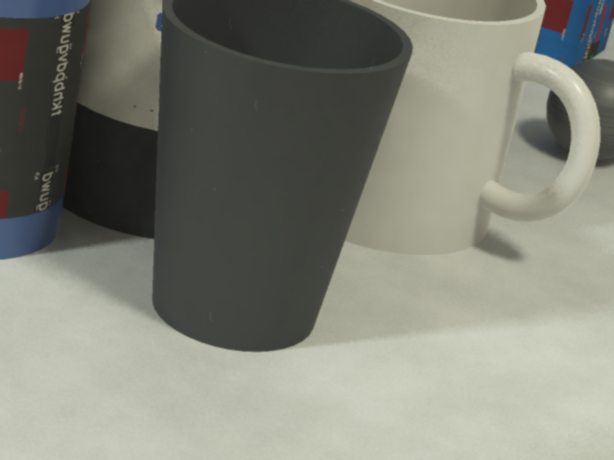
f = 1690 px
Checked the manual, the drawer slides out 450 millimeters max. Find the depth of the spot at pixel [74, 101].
Approx. 545 millimeters
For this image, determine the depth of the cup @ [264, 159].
Approx. 485 millimeters
